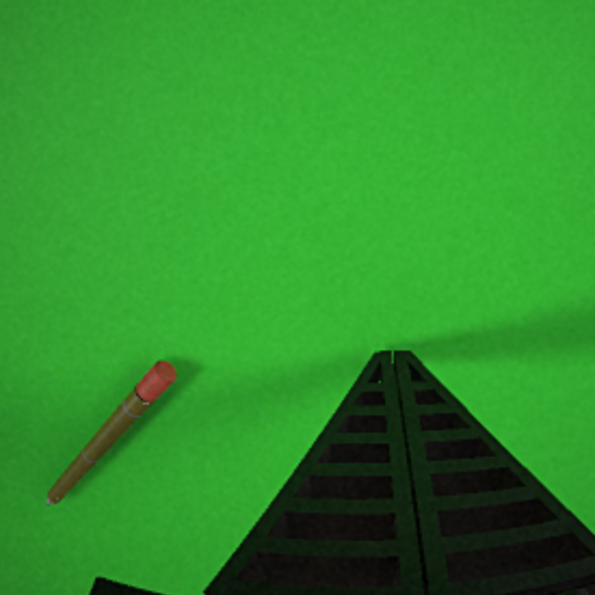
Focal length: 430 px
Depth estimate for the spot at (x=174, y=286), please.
0.106 metres
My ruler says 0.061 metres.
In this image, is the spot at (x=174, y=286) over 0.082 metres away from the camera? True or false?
False
